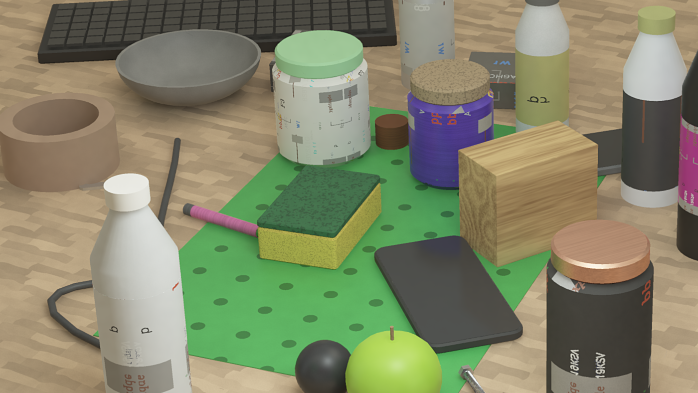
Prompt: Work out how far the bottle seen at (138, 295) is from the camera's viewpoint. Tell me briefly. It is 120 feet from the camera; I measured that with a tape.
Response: 120 feet can't be right. It looks like about 4.2 feet.

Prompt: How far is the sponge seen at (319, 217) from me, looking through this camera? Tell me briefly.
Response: It's 5 feet away.

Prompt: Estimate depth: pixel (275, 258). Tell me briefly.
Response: Roughly 5.1 feet.

